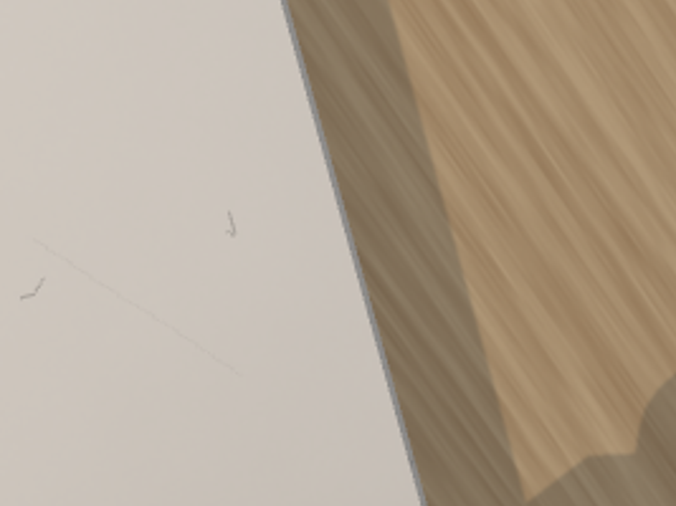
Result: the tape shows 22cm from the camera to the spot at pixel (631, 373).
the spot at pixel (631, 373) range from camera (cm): 22
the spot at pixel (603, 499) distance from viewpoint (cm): 22
